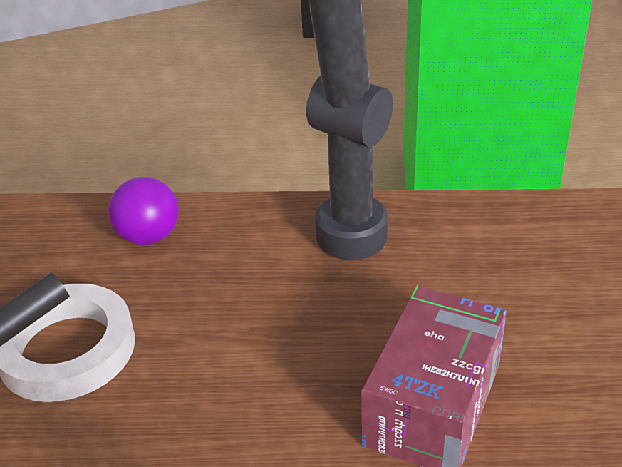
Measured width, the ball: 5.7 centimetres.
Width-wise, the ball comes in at 5.7 centimetres.
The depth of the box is 55 centimetres.
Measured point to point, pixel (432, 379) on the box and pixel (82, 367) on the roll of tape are 25.3 centimetres apart.
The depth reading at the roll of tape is 60.8 centimetres.
